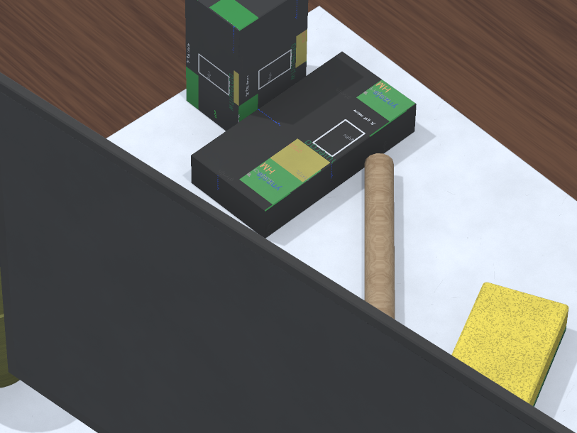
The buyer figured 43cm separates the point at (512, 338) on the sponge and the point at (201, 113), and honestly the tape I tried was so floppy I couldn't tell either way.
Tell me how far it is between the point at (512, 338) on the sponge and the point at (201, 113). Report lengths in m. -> Estimated: 0.38 metres.
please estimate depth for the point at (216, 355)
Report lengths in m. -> Roughly 2.18 metres from the viewpoint.
